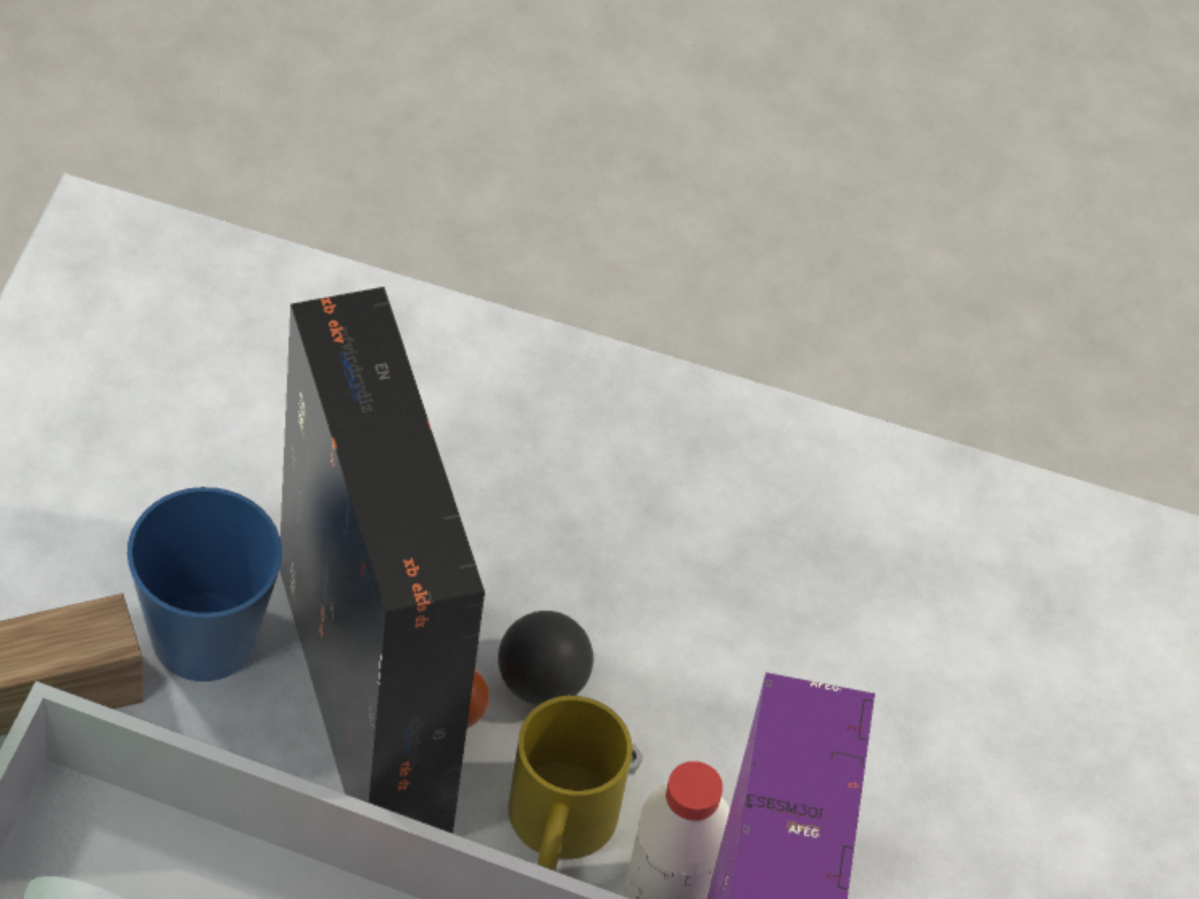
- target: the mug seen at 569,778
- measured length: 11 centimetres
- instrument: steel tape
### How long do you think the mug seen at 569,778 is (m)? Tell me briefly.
0.11 meters end to end.

